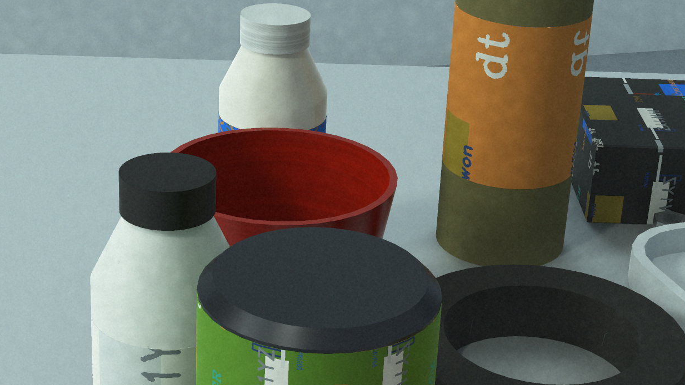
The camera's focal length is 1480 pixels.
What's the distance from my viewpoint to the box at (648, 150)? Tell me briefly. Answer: The box at (648, 150) has a depth from the camera of 70.5 cm.
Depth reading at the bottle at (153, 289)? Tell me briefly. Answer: The bottle at (153, 289) is at a depth of 45 cm.
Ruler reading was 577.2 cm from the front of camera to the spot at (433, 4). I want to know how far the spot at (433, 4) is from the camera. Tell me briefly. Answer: The z-distance from the camera to the spot at (433, 4) is 577.2 cm.
